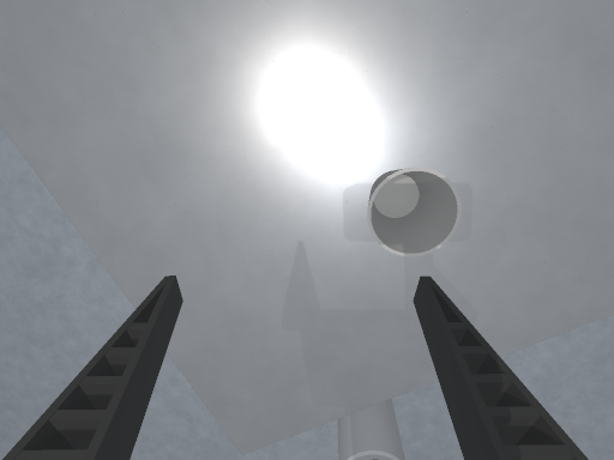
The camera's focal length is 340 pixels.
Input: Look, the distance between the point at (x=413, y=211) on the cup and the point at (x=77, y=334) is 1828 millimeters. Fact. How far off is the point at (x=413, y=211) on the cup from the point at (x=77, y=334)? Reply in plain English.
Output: You said it's 1828 millimeters.
